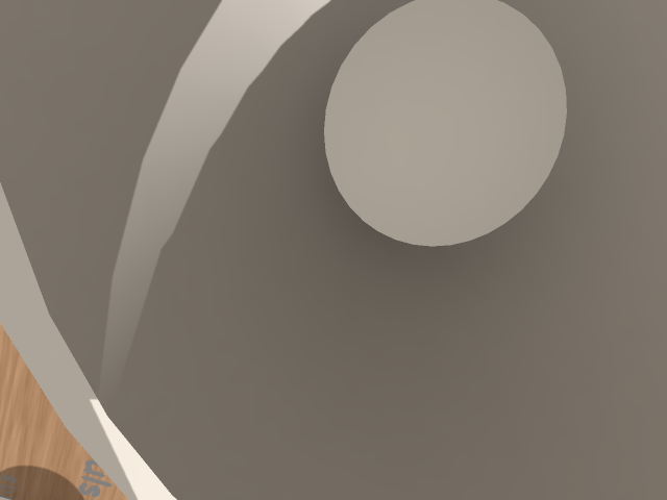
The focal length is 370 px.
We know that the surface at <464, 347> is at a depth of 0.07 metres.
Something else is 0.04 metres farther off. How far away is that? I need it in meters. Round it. That would be 0.11 metres.
